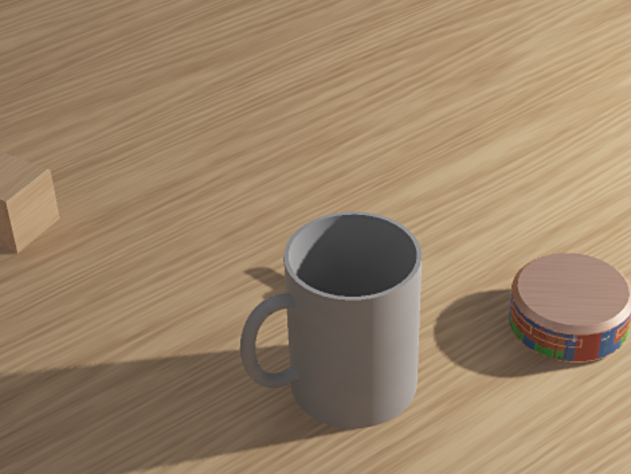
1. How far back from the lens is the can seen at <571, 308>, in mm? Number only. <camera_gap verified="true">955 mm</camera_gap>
955
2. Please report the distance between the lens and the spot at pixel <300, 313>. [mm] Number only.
870
